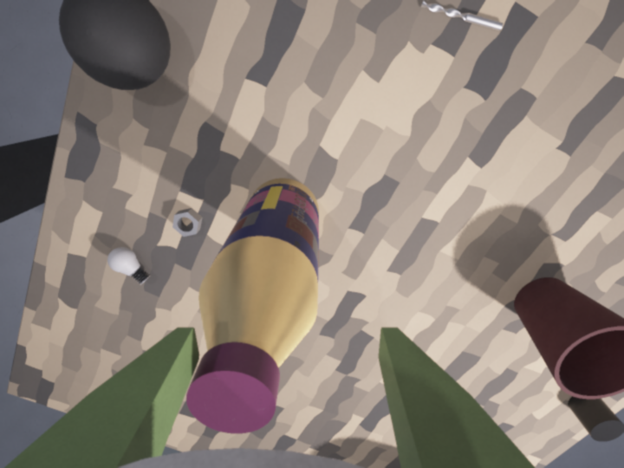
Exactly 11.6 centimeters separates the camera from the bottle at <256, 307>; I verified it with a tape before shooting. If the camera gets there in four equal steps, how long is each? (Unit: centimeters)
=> 2.9 centimeters.
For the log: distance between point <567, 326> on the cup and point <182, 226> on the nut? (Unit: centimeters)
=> ~25.6 centimeters.
